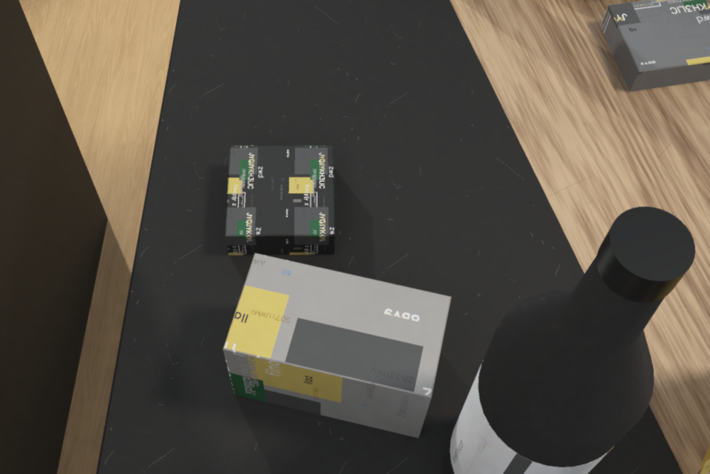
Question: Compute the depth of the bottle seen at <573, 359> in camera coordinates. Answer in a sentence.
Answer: The distance from the camera to the bottle seen at <573, 359> is 365 millimeters.

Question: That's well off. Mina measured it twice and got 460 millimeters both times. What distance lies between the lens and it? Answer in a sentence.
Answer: The z-distance from the camera to the bottle seen at <573, 359> is 460 millimeters.

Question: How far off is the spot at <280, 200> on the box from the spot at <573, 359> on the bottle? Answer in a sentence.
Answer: The direct distance between the spot at <573, 359> on the bottle and the spot at <280, 200> on the box works out to 395 millimeters.

